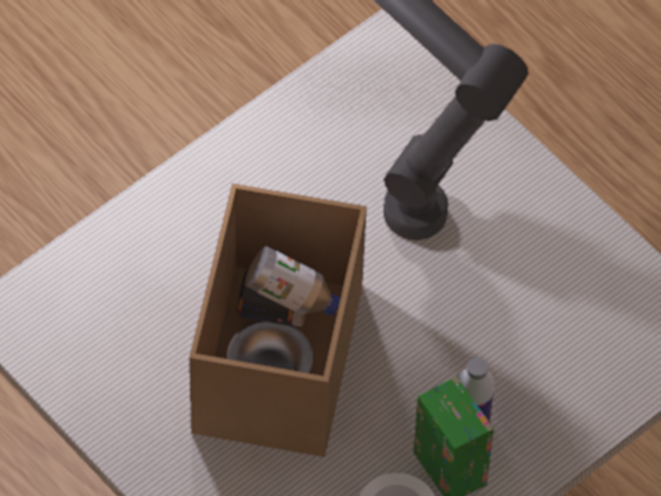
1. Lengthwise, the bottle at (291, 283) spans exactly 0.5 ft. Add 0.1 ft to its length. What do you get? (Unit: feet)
0.6 ft.
